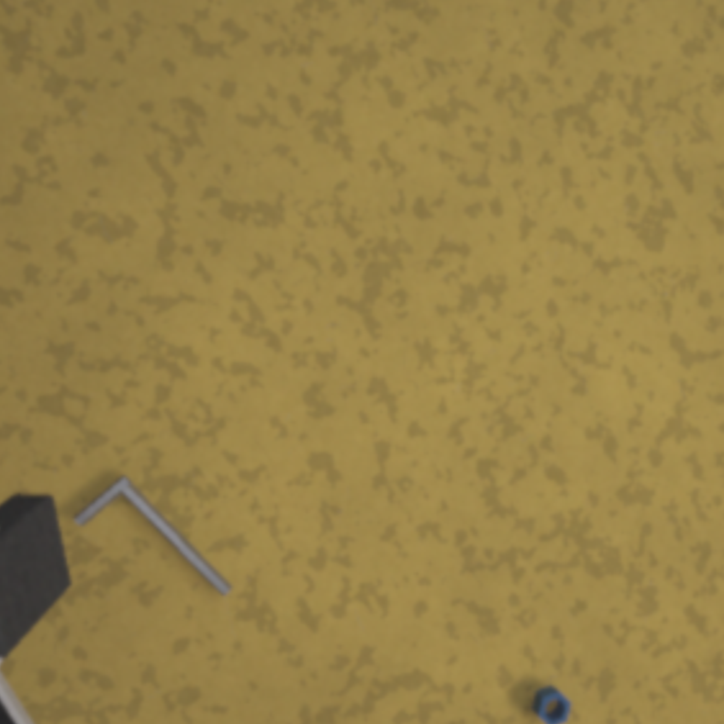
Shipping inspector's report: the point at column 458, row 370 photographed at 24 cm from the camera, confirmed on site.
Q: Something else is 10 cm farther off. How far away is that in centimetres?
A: 34 cm
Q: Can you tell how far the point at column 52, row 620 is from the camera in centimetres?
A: 21 cm
